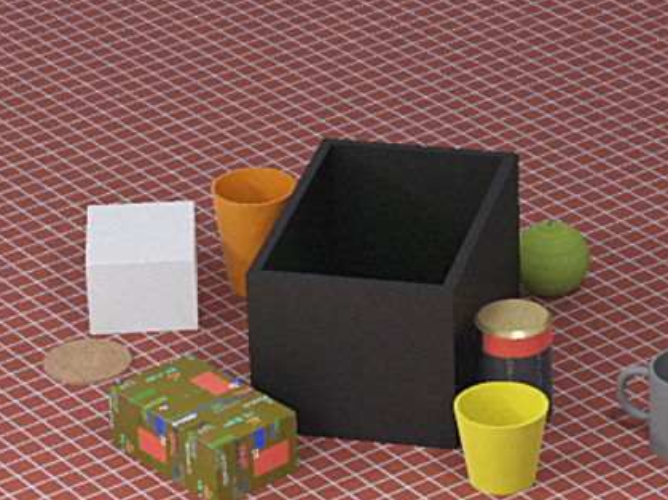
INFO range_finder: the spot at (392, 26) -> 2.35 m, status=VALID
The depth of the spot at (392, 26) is 2.35 m.
